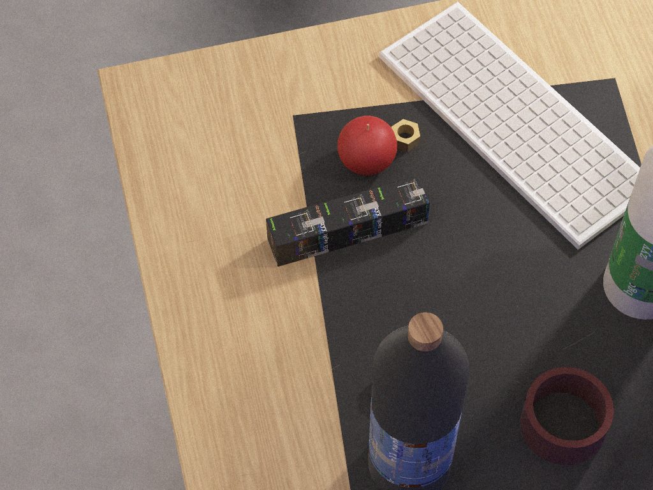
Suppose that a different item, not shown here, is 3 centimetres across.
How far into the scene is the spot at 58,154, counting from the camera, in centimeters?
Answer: 248 centimetres
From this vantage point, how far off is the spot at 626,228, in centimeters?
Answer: 145 centimetres
